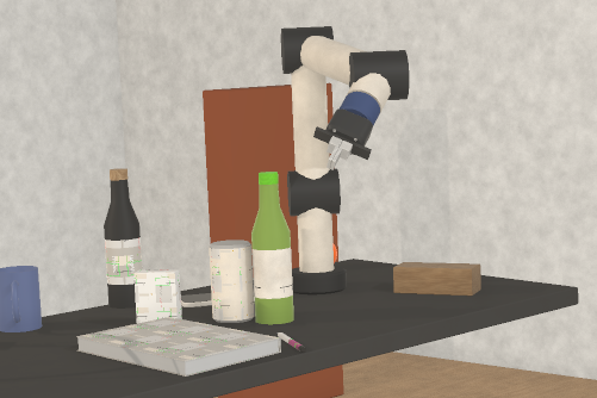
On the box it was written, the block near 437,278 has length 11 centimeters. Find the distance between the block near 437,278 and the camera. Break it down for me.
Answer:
True span = 11.0 cm, as given
Opposite edges: (393, 277), (480, 279)
Apparent span = √((480 − 393)² + (279 − 277)²) = 87 px
Focal length ≈ 1320 px
Depth = focal length × true span ÷ apparent span = 1320 × 11.0 ÷ 87 = 166.9 cm
